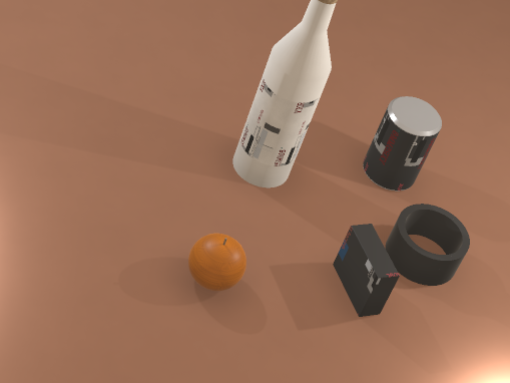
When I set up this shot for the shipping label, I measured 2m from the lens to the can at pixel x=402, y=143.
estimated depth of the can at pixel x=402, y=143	2m
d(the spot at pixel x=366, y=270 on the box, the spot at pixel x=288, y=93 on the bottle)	0.27m
